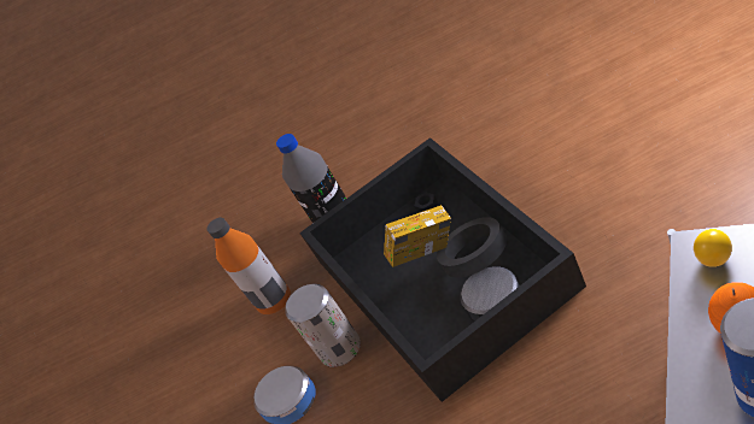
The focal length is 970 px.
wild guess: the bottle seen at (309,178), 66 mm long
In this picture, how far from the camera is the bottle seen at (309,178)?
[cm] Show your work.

Real span ~ 14.2 cm
Edge pixels: (281, 136), (330, 209)
Span in the image = sqrt((330 - 281)**2 + (209 - 136)**2) = 88 px
Distance from the camera = focal length * real span / span in the image = 970 * 14.2 / 88 = 156.5 cm
